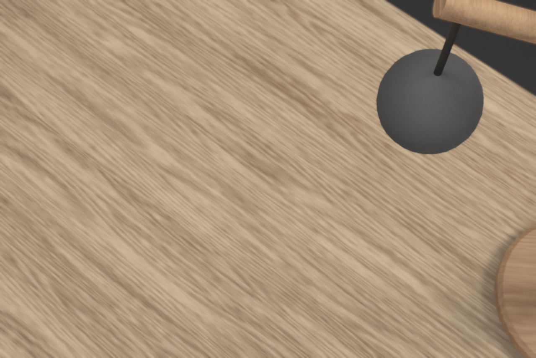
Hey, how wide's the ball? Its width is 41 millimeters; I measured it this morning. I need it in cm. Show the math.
Actual size: about 4.1 cm, as given
Answer: 4.1 cm
